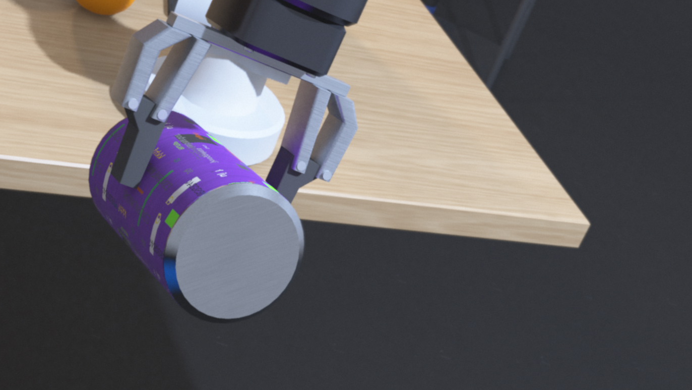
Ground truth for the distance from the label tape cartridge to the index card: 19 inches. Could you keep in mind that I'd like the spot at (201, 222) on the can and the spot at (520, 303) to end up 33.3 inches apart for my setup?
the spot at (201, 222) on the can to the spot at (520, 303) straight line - 73.6 inches.
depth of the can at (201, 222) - 26.7 inches.
